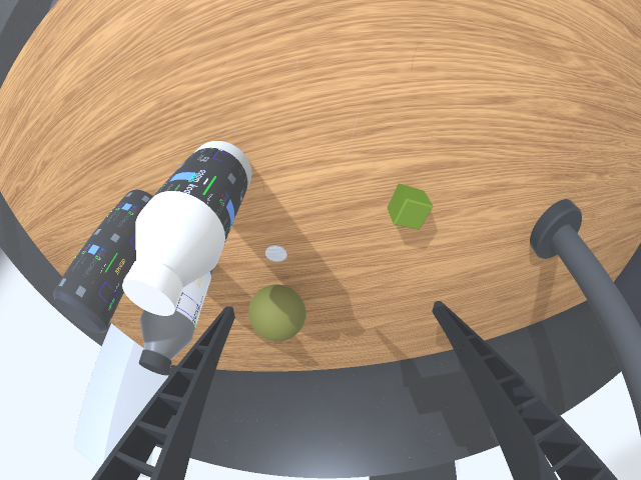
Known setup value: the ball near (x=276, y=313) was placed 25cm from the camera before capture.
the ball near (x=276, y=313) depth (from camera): 25cm.
